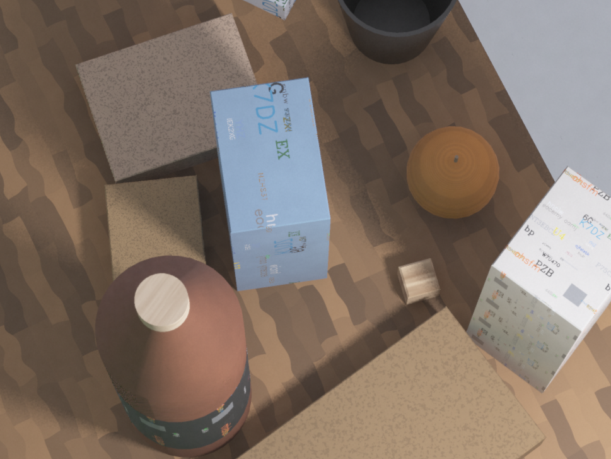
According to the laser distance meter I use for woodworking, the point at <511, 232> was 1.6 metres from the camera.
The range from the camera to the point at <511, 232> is 1.6 metres.
